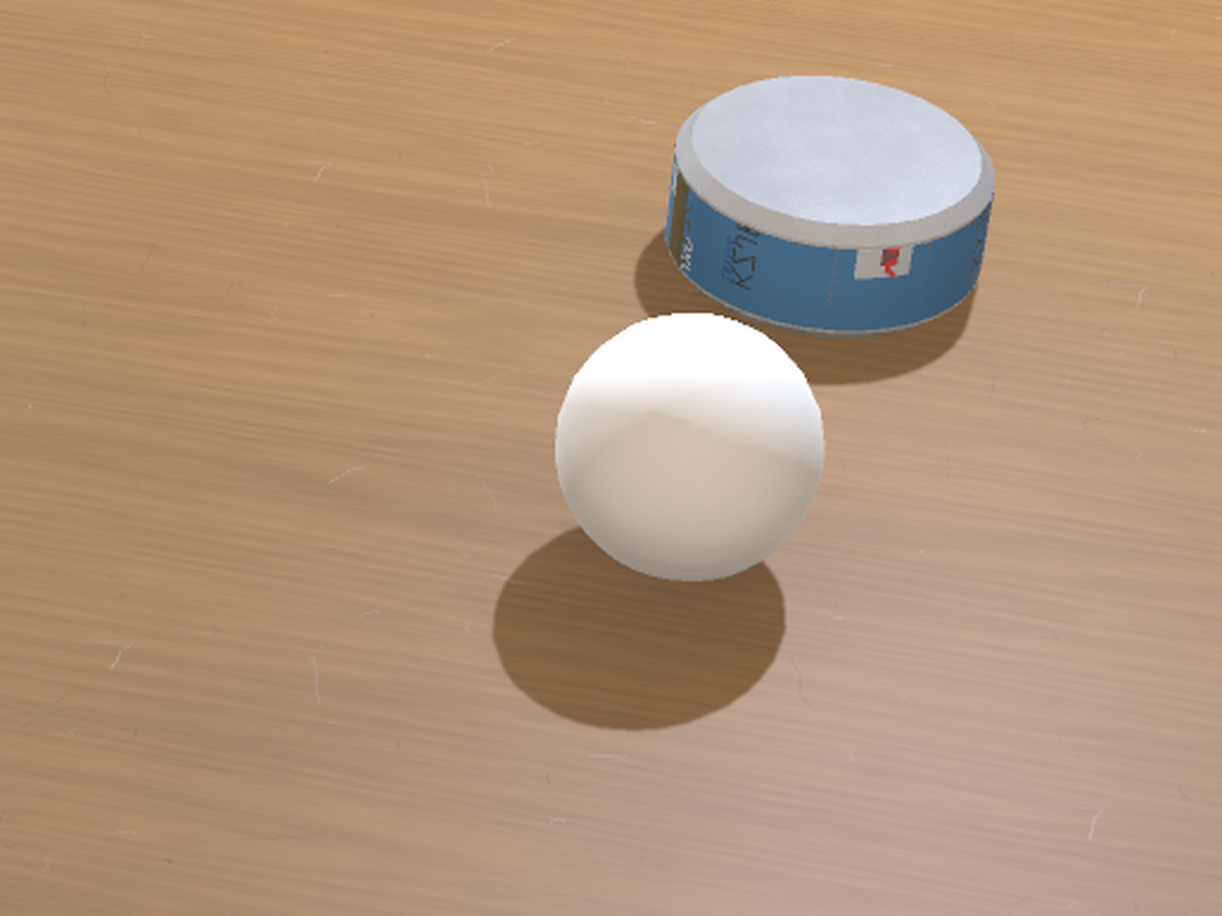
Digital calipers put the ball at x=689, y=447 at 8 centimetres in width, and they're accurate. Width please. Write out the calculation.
Physical span = 8.0 cm, as given
There's nothing to calculate: the width is 8.0 cm.
